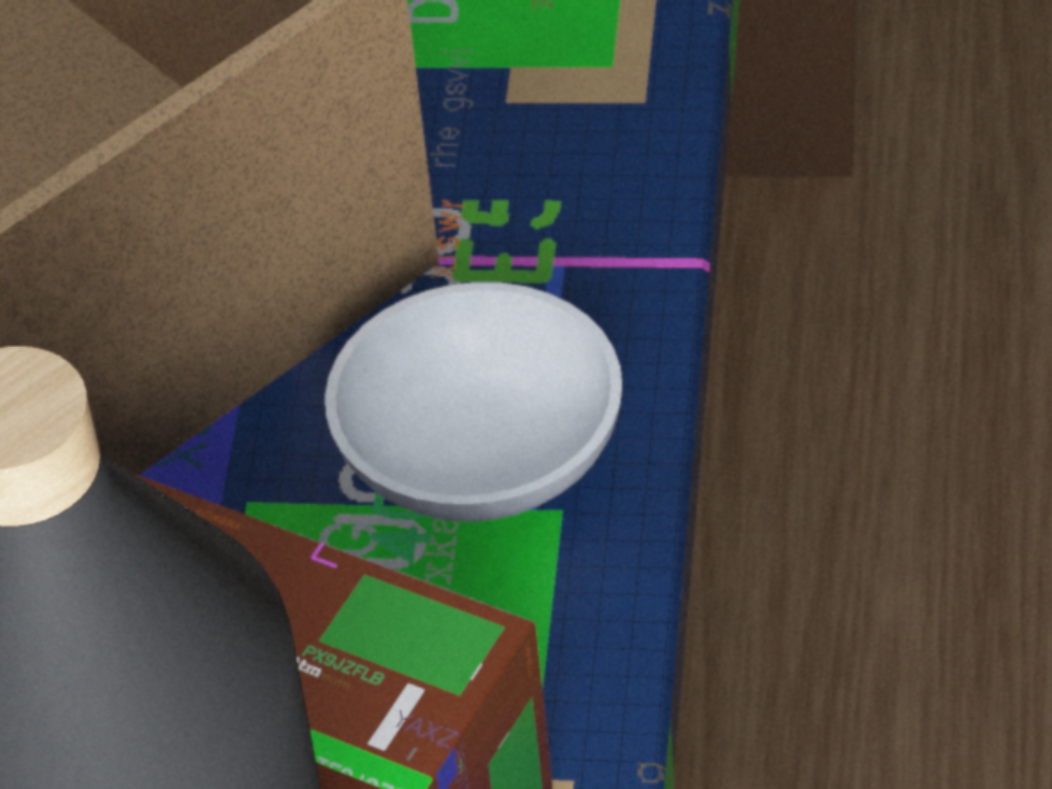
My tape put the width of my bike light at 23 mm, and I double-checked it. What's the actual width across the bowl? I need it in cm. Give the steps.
Depth ≈ 104.7 cm
Edges: (326, 401), (619, 401)
Size in the image = 619 - 326 = 293 px
Focal length ≈ 3700 px
Physical size = depth × size in the image / focal length = 104.7 × 293 / 3700 = 8.3 cm
